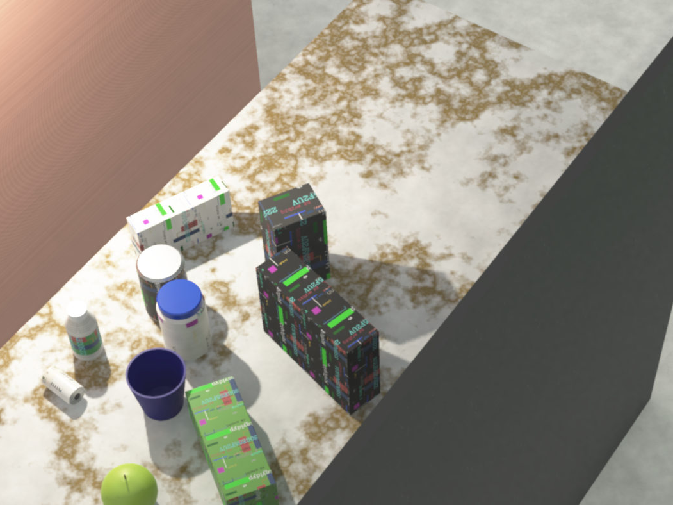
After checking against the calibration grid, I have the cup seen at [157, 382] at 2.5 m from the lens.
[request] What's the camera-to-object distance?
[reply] 2.5 m.
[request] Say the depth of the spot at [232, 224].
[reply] 2.72 m.
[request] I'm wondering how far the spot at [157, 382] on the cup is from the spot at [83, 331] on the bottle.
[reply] 0.15 m.
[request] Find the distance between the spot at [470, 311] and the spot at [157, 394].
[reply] 0.68 m.
